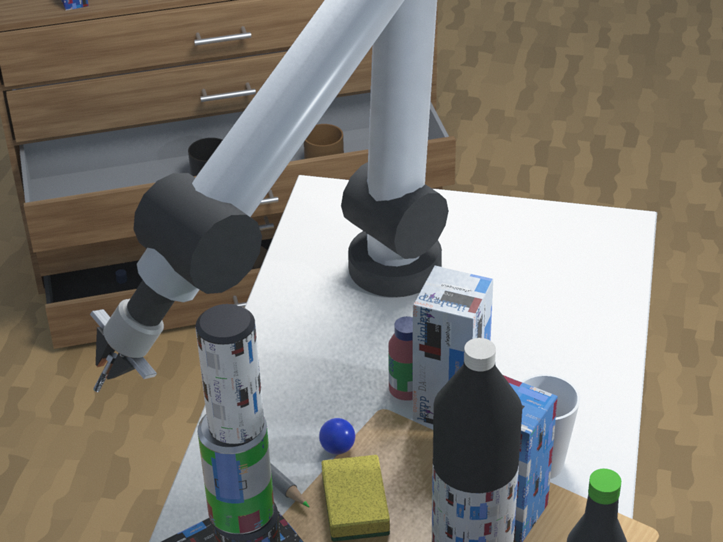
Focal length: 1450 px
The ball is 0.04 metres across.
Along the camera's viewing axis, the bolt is 1.59 metres out.
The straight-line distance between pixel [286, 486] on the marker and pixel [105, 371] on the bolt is 0.24 metres.
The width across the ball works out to 0.04 metres.
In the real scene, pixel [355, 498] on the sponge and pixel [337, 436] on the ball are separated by 0.09 metres, point to point.
